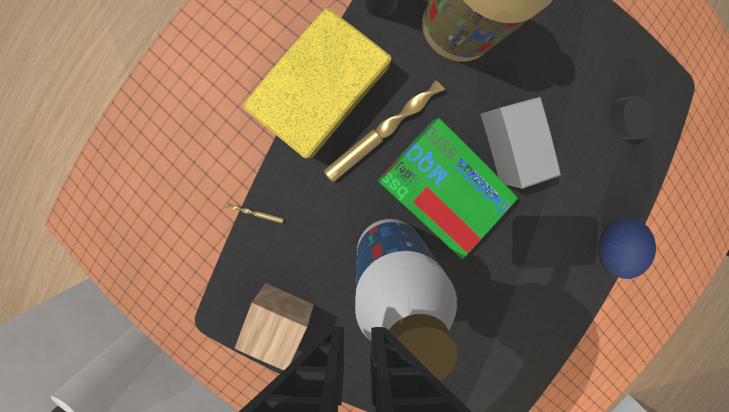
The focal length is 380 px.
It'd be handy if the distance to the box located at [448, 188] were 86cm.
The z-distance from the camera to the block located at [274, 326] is 27.8cm.
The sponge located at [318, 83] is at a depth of 26.1cm.
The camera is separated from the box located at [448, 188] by 28.1cm.
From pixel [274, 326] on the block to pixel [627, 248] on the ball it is 30.3cm.
